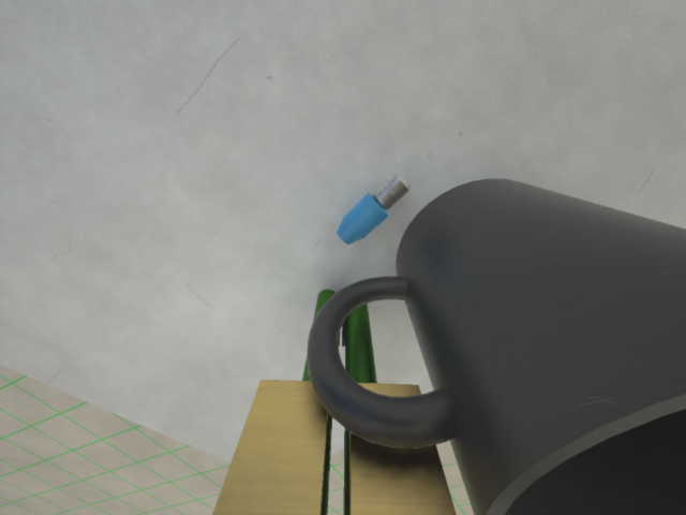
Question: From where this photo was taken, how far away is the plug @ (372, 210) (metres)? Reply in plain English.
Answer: Seen from the camera, the plug @ (372, 210) lies at a depth of 0.101 m.

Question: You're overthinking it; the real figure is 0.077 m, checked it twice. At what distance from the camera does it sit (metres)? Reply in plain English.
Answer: The depth of the plug @ (372, 210) is 0.077 m.

